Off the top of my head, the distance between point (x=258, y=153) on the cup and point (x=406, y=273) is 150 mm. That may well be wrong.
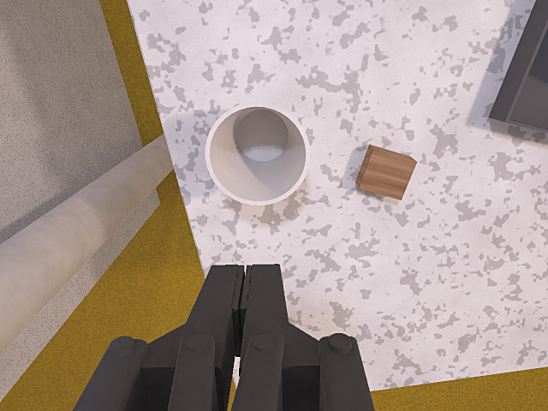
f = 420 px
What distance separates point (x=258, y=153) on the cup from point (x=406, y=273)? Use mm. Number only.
177
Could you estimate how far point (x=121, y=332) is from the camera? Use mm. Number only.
1454
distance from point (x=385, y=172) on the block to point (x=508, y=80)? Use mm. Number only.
115
